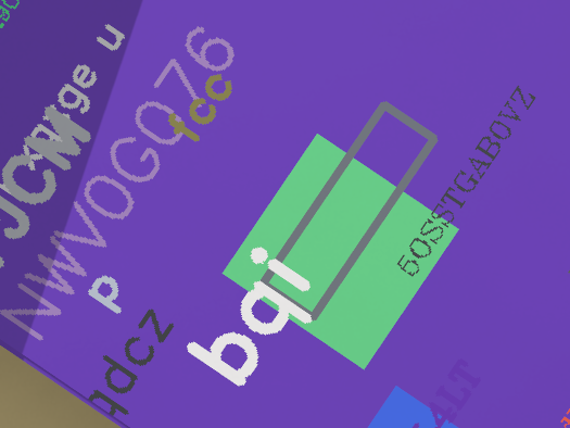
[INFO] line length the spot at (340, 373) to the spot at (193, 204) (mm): 45
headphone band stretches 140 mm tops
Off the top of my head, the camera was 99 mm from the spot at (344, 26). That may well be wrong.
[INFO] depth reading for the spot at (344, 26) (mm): 807
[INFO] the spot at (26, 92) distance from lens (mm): 805
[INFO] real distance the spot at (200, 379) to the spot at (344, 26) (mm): 76
